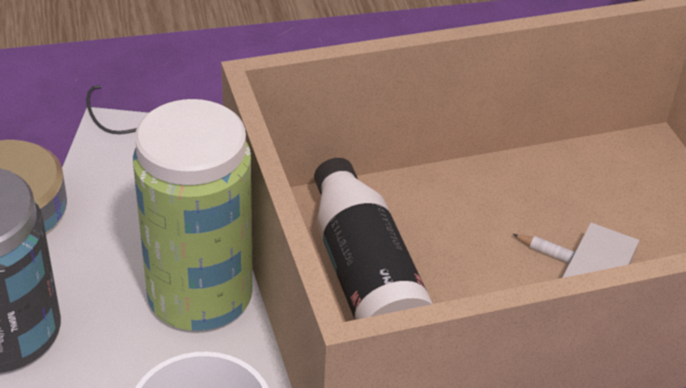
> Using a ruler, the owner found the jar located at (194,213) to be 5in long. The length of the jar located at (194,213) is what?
5in
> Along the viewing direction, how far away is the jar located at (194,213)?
23in
